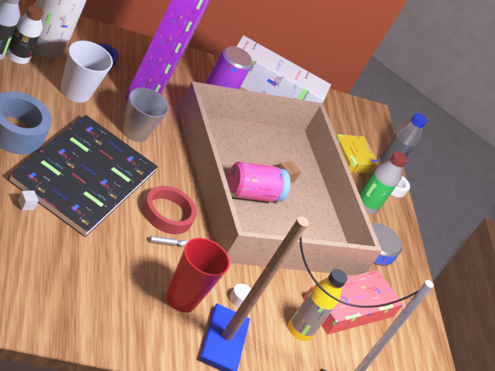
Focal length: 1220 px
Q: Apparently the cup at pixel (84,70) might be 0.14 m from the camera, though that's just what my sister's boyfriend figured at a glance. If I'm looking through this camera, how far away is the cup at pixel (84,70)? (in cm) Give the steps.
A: Physical span ≈ 7.6 cm
Edge pixels: (65, 67), (104, 76)
Span in pixels = sqrt((104 - 65)^2 + (76 - 67)^2) = 40 px
Depth = focal length * physical span / span in pixels = 1220 * 7.6 / 40 = 231.8 cm
